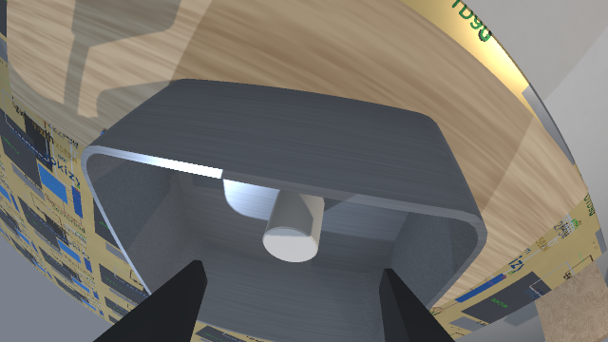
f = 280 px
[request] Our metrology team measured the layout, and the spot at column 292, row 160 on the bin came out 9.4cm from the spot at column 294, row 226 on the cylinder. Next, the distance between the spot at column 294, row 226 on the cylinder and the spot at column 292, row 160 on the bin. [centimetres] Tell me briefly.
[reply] It comes to 9.4cm.
